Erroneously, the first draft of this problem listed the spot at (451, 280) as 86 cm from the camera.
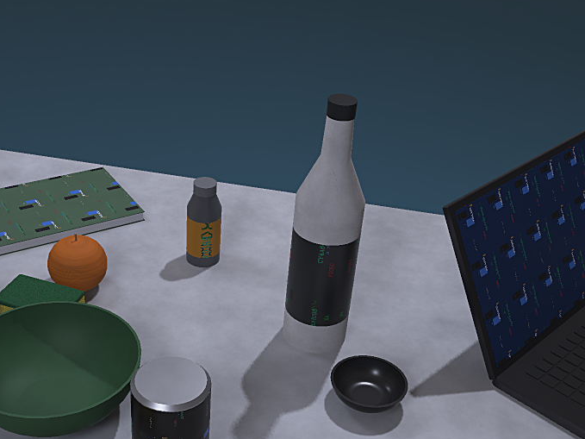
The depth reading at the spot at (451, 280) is 115 cm.
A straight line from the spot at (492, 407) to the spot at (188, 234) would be 44 cm long.
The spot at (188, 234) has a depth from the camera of 111 cm.
